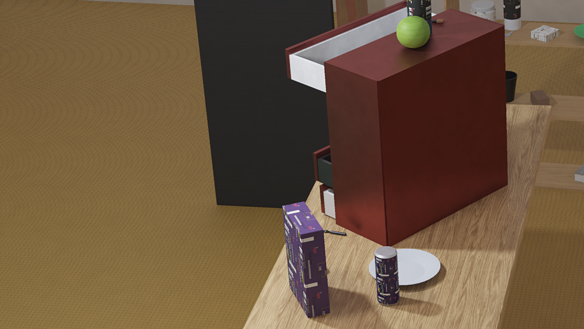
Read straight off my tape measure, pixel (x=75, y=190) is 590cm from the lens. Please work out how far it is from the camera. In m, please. 5.9 m
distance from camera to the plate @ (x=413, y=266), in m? 3.79 m
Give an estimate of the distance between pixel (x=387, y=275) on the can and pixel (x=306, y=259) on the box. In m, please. 0.19 m
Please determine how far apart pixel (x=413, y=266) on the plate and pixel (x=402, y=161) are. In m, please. 0.25 m
